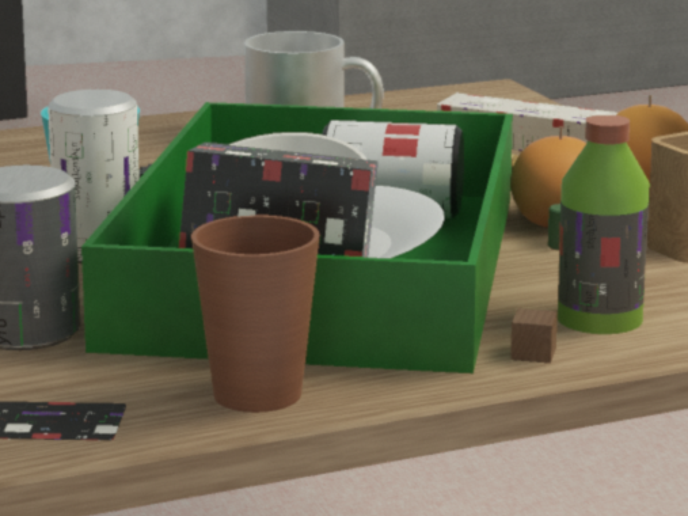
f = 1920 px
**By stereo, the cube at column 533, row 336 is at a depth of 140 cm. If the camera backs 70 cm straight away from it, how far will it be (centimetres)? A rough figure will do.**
210 cm

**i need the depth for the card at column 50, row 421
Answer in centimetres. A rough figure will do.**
about 131 cm

